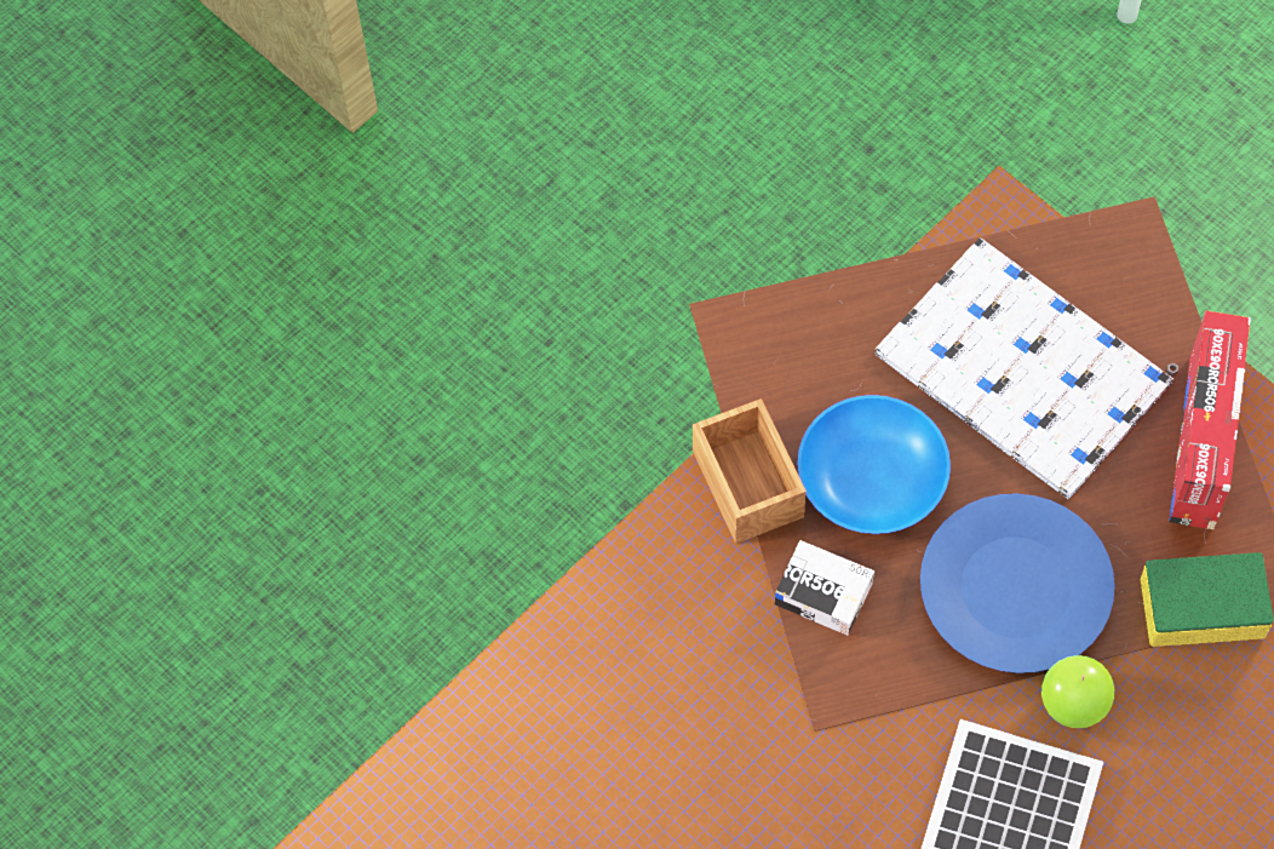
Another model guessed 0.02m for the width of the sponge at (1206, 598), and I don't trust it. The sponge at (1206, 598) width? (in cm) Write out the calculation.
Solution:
Distance ≈ 251.0 cm
Endpoints: (1204, 556), (1210, 642)
Span in pixels = √((1210 − 1204)² + (642 − 556)²) = 86 px
Focal length ≈ 2820 px
True span = distance × span in pixels ÷ focal length = 251.0 × 86 ÷ 2820 = 7.7 cm
